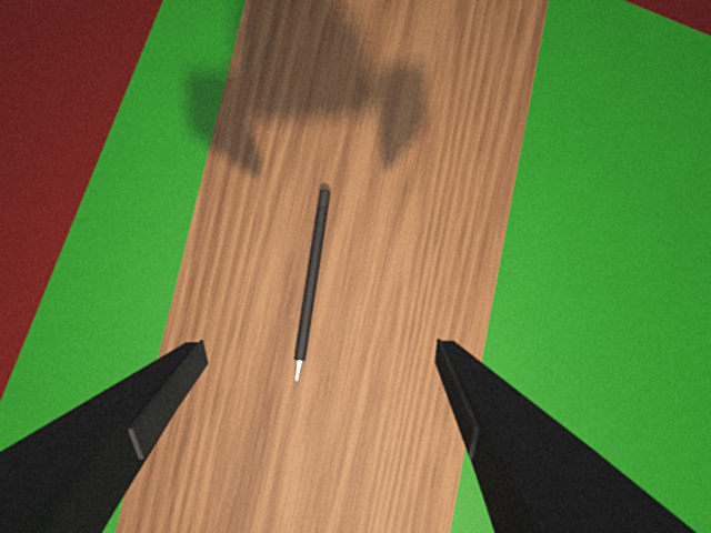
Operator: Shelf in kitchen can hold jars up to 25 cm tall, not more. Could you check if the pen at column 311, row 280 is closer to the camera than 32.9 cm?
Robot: Yes
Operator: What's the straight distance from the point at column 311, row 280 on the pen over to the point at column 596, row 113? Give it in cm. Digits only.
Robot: 25.9
